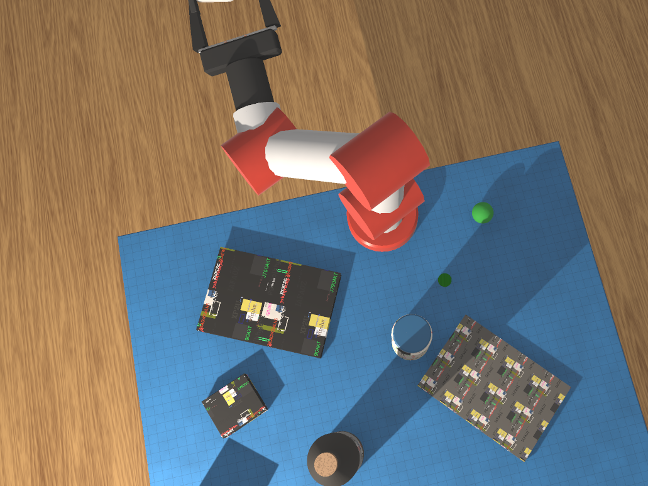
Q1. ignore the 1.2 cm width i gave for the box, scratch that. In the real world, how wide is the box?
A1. 8.7 cm

